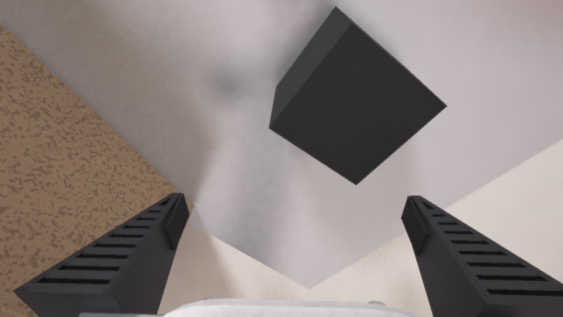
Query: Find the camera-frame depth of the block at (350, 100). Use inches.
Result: 3.9 inches
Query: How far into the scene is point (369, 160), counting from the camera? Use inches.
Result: 4.5 inches
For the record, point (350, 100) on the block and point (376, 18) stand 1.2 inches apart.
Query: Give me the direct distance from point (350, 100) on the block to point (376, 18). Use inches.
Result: 1.2 inches
